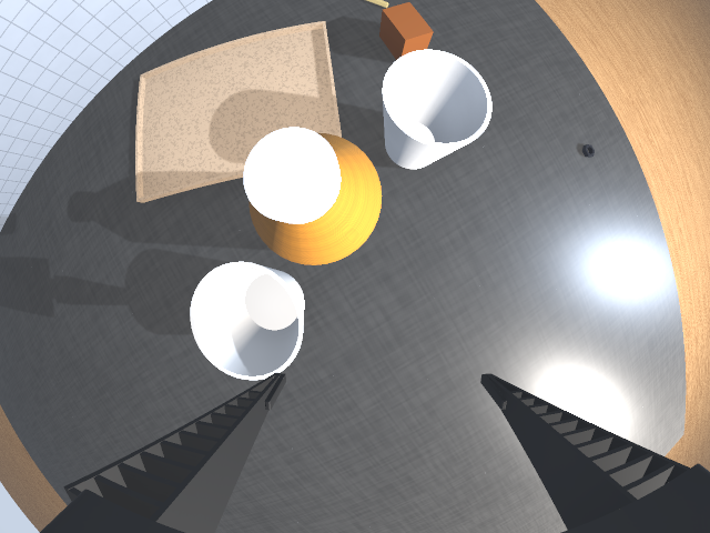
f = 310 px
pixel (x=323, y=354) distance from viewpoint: 276 millimetres.
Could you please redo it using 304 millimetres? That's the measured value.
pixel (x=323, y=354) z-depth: 304 millimetres.
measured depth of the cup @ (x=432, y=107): 245 millimetres.
